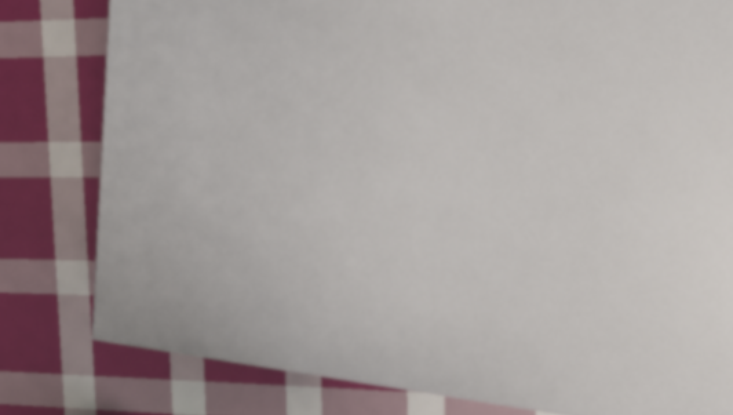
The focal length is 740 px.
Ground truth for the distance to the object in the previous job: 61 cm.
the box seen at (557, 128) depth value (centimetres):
12.8
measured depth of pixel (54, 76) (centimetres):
17
